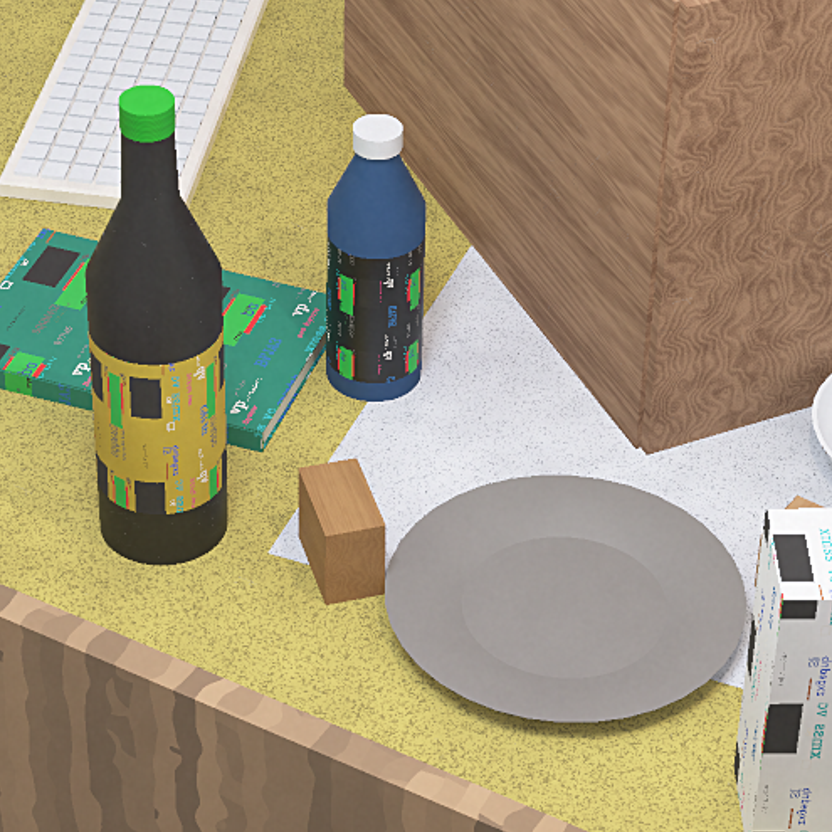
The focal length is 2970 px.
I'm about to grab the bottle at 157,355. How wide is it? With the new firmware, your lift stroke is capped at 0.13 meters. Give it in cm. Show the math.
Distance from the camera ≈ 165.8 cm
Edge pixels: (88, 328), (222, 321)
Apparent size = √((222 - 88)² + (328 - 321)²) = 134 px
Real size = distance from the camera × apparent size / focal length = 165.8 × 134 / 2970 = 7.5 cm
